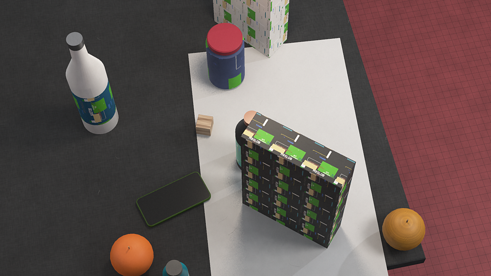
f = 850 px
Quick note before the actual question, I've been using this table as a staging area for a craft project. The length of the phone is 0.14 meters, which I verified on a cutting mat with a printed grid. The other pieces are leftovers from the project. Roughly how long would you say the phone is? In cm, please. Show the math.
True size ~ 14.0 cm, as given
Answer: 14.0 cm
